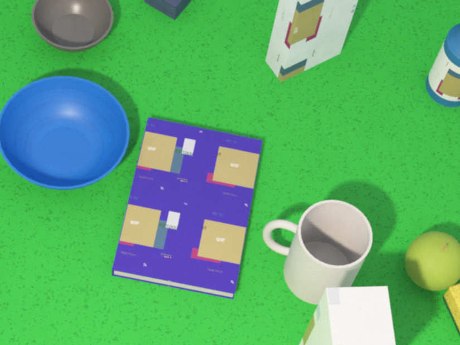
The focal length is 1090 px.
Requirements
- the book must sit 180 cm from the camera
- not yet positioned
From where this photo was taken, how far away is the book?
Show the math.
Physical size ≈ 14.7 cm
Endpoints: (129, 196), (247, 219)
Apparent size = √((247 - 129)² + (219 - 196)²) = 120 px
Distance from the camera = focal length · physical size / apparent size = 1090 · 14.7 / 120 = 133.5 cm
